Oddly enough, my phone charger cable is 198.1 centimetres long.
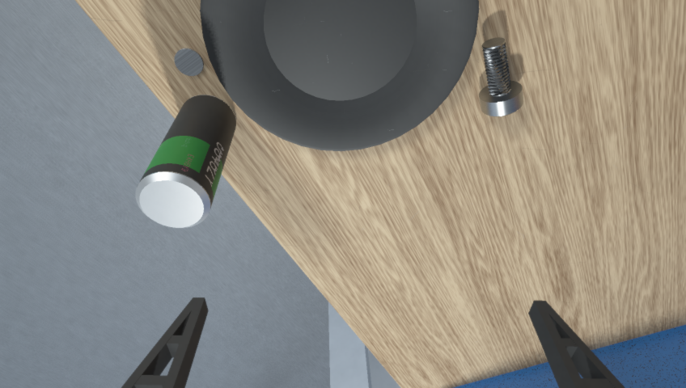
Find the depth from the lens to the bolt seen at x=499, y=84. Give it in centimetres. 37.3
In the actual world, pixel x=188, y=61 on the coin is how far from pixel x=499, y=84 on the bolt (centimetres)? 27.8
